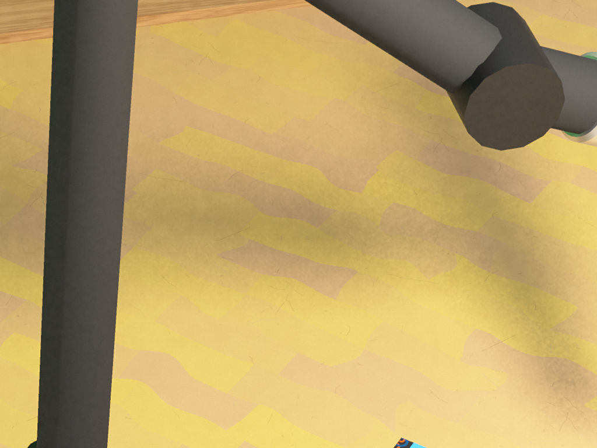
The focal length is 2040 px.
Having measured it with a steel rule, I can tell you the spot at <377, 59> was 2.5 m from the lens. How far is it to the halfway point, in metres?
1.25
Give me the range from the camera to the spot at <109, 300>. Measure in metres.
1.58
